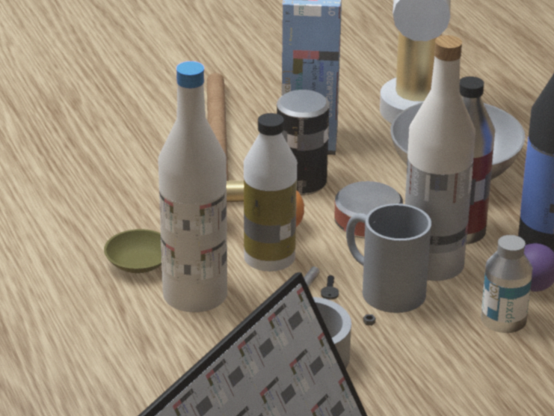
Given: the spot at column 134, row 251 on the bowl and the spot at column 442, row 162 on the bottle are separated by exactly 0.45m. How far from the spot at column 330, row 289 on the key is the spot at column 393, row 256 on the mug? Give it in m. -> 0.12m
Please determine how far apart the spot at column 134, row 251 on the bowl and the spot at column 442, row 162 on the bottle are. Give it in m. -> 0.45m
